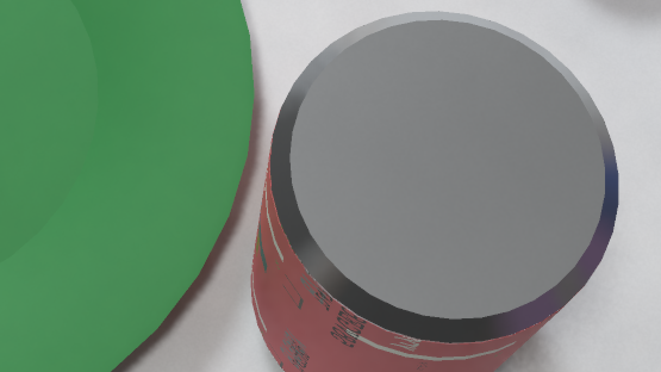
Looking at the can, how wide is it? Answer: 7.2 centimetres
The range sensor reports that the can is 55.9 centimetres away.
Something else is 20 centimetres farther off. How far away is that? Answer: 75.9 centimetres
